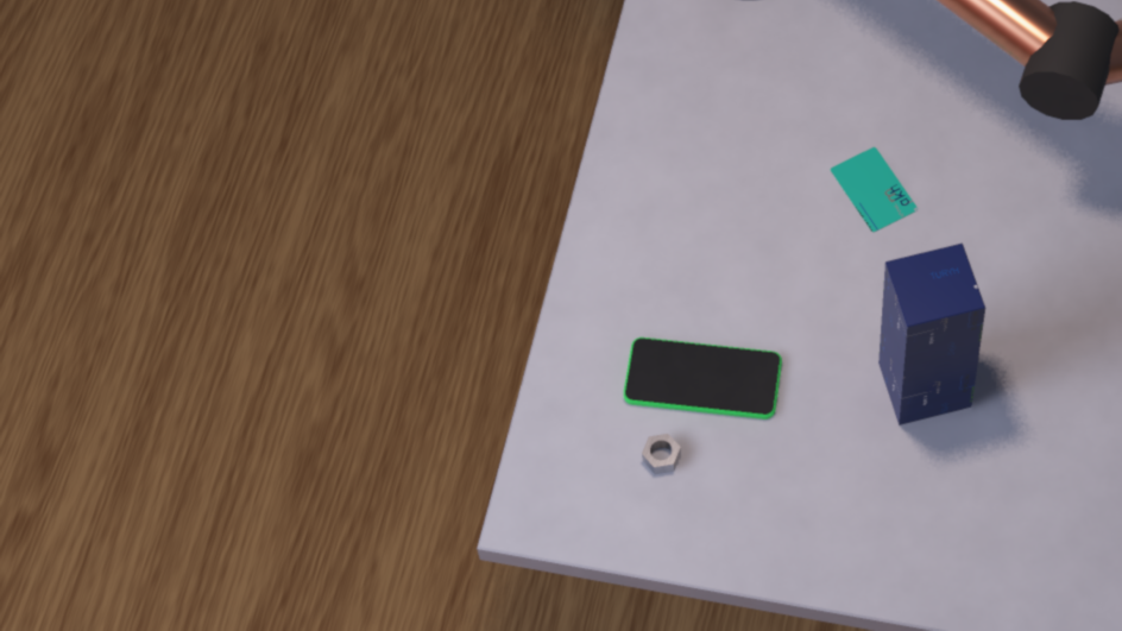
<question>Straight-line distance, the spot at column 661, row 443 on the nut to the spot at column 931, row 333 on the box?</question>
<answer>0.3 m</answer>
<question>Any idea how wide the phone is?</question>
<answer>0.07 m</answer>
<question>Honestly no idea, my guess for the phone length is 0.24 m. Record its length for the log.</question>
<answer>0.15 m</answer>
